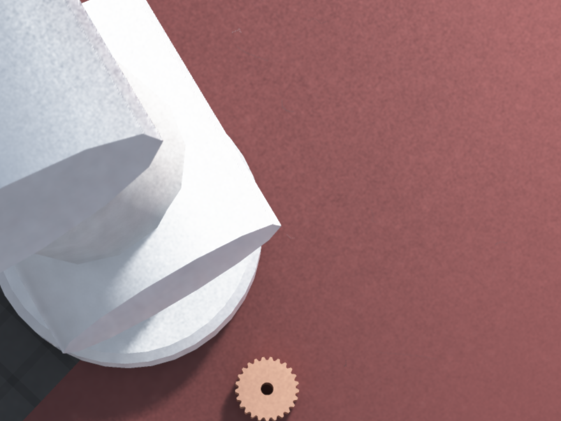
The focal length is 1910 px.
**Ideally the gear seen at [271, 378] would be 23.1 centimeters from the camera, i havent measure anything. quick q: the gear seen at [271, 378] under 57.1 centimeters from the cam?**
No

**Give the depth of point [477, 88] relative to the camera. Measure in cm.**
87.6

